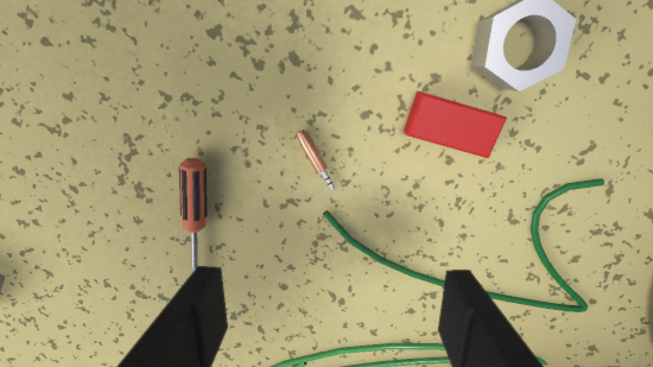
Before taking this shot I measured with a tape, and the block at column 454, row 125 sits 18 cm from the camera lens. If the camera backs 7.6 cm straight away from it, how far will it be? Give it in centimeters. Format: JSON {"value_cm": 25.6}
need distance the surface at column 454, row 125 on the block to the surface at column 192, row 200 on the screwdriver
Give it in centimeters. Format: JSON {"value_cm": 15.6}
